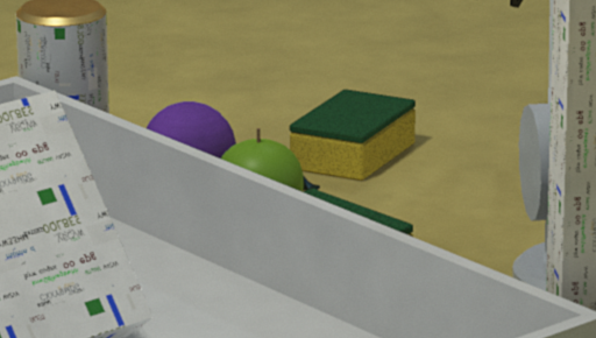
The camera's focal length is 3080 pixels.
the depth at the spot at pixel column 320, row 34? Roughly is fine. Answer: About 2.6 m.
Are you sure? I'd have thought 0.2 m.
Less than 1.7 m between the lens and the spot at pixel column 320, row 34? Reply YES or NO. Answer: NO
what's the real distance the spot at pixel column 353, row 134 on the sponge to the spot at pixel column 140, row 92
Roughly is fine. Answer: 0.3 m
